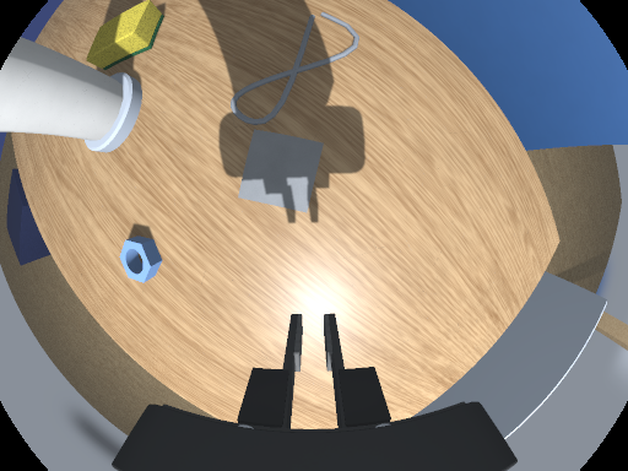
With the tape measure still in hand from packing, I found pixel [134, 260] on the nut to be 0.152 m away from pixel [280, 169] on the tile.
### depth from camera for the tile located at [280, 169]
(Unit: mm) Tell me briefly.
145 millimetres.

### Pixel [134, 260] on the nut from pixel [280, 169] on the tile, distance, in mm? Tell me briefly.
152 millimetres

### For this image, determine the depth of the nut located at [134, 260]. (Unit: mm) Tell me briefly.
The depth is 150 millimetres.

